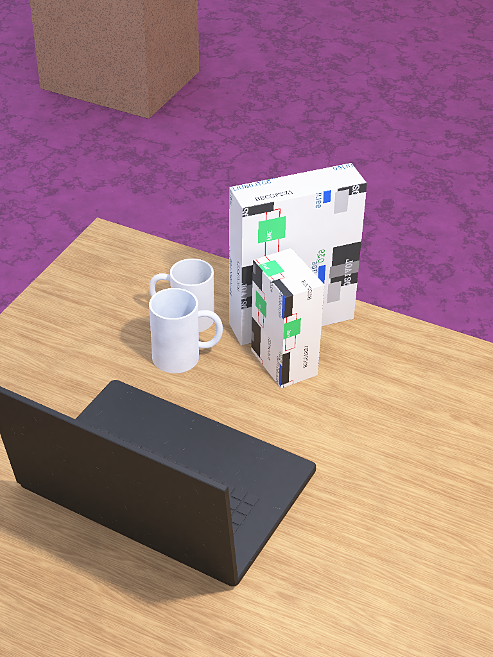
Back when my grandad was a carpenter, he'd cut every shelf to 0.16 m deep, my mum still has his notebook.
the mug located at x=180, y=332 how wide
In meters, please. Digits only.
0.11
